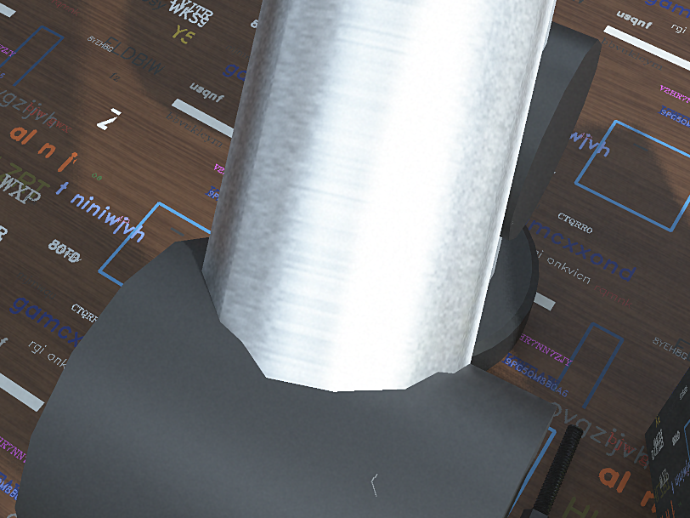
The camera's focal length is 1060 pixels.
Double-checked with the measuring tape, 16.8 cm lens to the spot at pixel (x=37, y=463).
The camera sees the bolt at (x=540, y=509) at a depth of 38.5 cm.
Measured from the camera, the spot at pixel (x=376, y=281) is 16.4 cm away.
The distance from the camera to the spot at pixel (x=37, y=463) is 16.8 cm.
